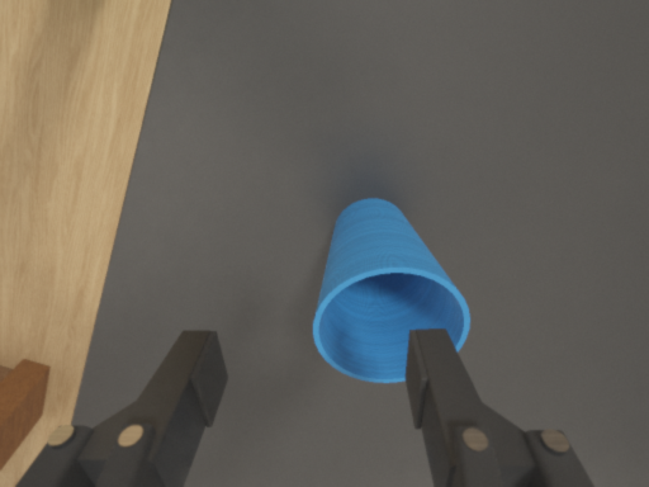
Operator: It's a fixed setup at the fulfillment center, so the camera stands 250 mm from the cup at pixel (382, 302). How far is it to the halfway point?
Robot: 125 mm
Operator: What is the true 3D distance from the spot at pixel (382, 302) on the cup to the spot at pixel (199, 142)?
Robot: 168 mm
